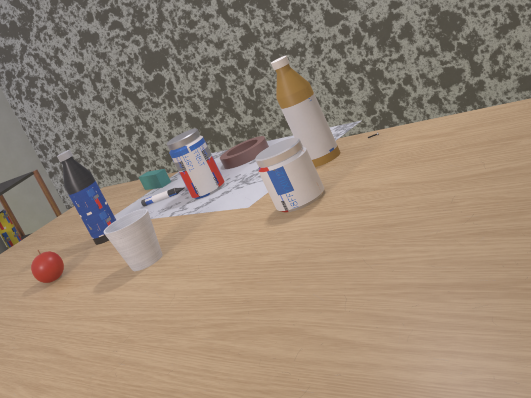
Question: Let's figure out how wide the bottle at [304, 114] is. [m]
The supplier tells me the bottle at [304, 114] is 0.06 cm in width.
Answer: About 0.06 m, going by the photo. Is 0.06 cm a typo?

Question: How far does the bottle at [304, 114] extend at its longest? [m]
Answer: 0.2 m

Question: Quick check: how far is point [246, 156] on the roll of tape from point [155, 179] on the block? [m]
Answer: 0.28 m

